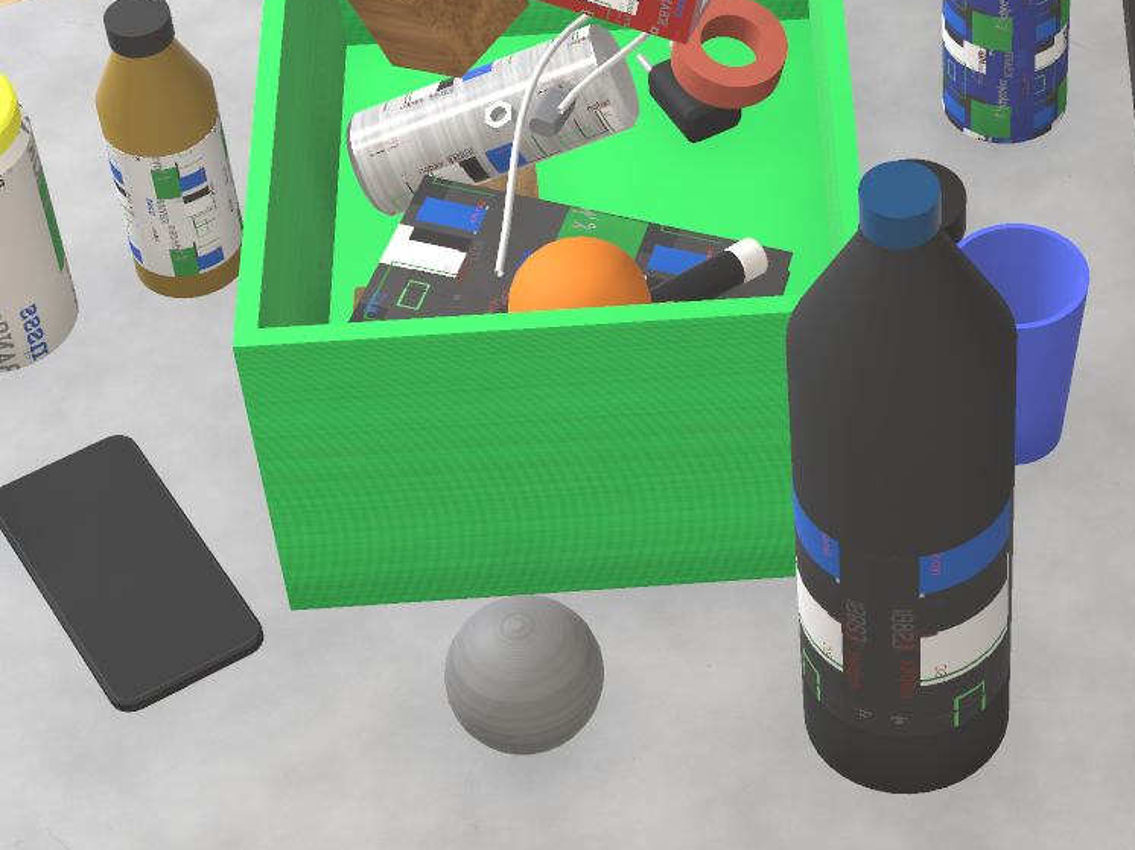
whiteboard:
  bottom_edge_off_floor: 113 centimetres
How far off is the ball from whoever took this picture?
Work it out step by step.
True size ≈ 6.5 cm
Opposite edges: (445, 674), (603, 674)
Size in the image = 603 - 445 = 158 px
Focal length ≈ 3310 px
Distance from the camera = focal length * true size / size in the image = 3310 * 6.5 / 158 = 136.2 cm
